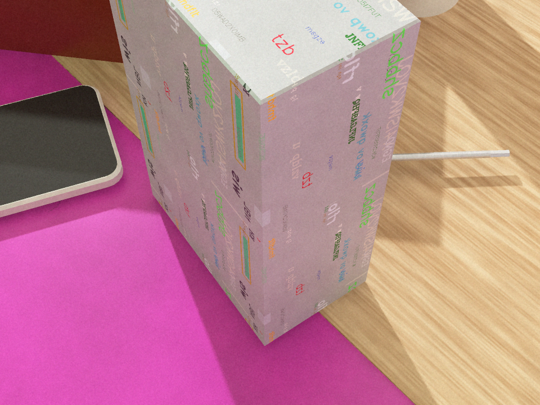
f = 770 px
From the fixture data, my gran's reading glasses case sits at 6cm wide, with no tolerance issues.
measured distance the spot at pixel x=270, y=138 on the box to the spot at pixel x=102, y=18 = 22cm
